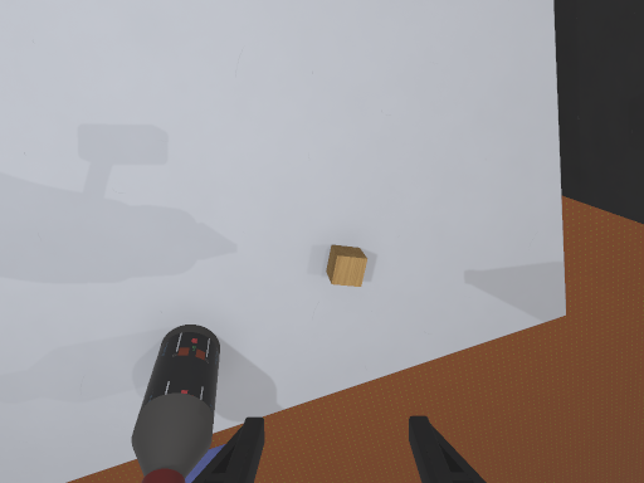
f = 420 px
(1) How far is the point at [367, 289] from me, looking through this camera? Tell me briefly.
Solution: The point at [367, 289] sits 46.5 cm from the camera.
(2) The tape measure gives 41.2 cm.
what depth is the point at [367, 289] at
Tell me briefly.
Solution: Relative to the camera, the point at [367, 289] sits at a depth of 41.2 cm.
